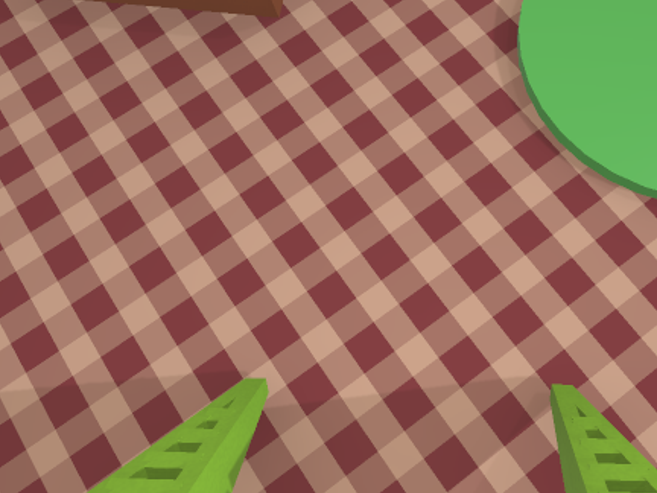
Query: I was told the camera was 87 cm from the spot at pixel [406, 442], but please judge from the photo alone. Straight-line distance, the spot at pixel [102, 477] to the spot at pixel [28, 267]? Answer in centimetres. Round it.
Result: 6 cm
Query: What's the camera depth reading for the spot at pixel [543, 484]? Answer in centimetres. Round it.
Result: 10 cm
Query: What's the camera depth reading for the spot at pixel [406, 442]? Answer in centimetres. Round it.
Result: 11 cm
